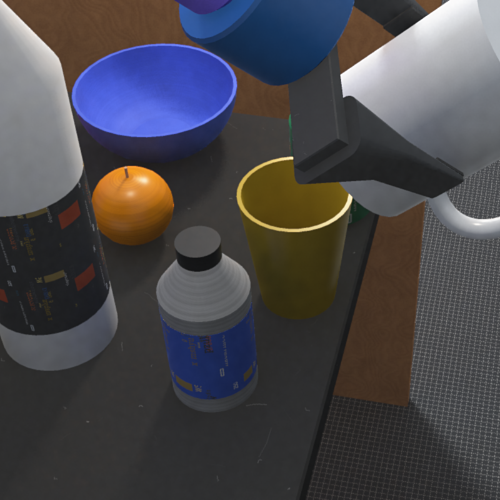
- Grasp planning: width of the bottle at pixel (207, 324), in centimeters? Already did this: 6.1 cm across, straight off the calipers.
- 6.1 centimetres
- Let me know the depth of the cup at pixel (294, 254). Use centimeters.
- around 71.6 centimetres
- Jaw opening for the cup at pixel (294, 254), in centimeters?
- around 7.5 centimetres
